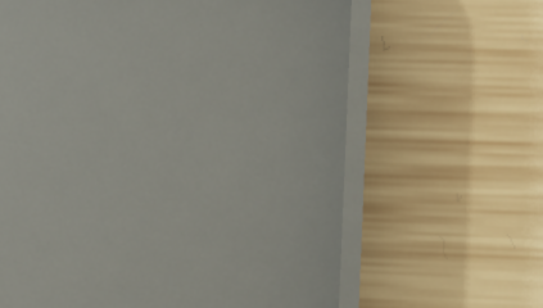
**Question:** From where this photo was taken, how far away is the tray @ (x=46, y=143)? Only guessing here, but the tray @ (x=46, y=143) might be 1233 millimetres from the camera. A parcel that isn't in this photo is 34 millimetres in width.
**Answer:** 217 millimetres

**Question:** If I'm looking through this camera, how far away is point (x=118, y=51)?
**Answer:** 216 millimetres

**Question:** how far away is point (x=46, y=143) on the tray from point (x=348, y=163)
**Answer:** 67 millimetres

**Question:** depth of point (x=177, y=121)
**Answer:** 214 millimetres

